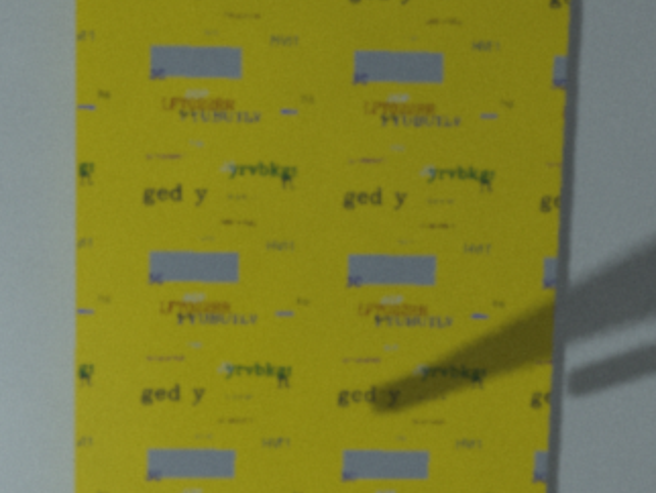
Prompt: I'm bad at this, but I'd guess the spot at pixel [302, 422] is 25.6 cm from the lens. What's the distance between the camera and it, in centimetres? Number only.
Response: 23

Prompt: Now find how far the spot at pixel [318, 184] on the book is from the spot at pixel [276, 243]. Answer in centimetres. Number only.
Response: 2.5

